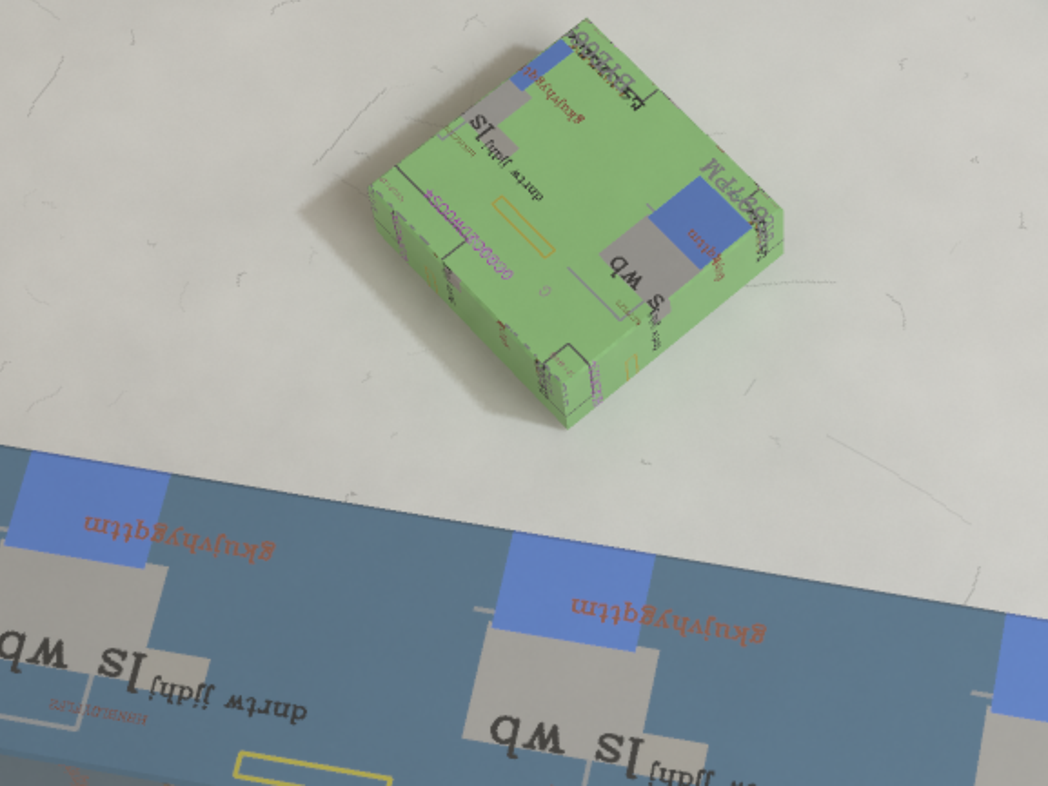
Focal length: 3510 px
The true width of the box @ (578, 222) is 8.2 centimeters.
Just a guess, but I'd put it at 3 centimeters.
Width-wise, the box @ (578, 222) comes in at 8.2 centimeters.
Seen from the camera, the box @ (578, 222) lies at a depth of 94 centimeters.
